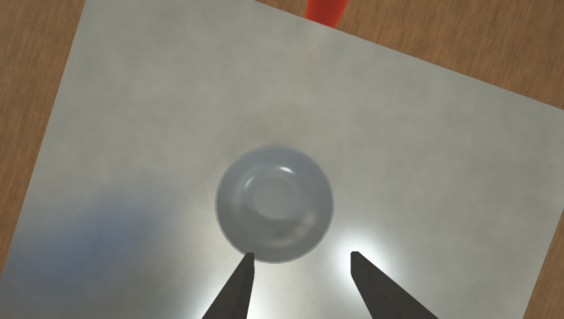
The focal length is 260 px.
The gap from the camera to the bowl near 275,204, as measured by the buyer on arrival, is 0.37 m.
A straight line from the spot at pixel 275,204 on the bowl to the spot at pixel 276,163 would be 0.06 m long.
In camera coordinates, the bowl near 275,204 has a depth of 0.37 m.
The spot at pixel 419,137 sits 0.374 m from the camera.
